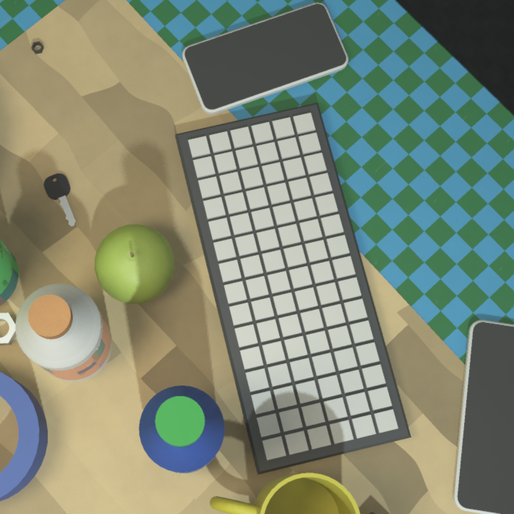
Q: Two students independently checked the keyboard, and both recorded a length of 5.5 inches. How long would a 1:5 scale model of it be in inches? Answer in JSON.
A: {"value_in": 1.1}
